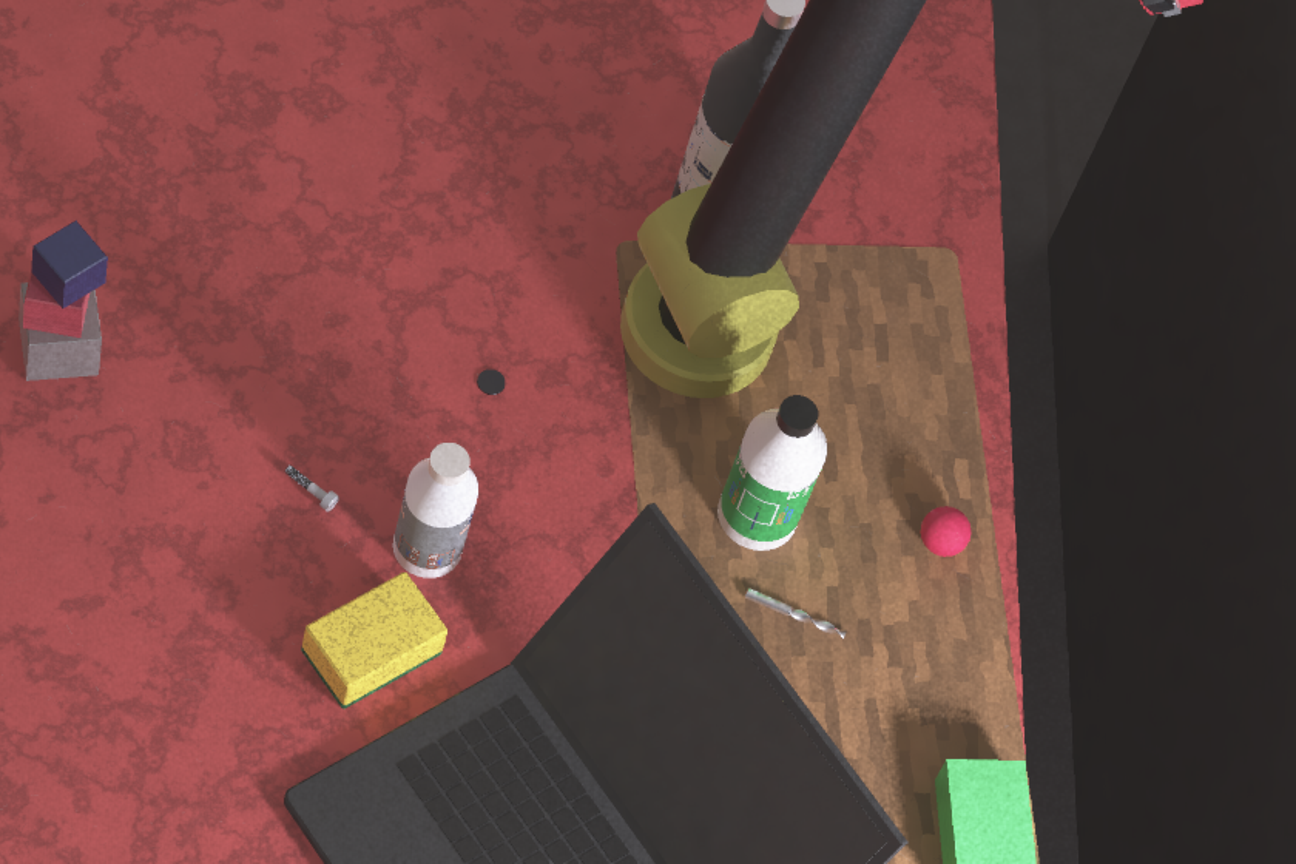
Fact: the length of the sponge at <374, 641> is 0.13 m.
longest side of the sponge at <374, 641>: 0.13 m
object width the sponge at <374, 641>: 0.09 m
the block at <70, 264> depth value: 3.94 m
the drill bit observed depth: 4.06 m
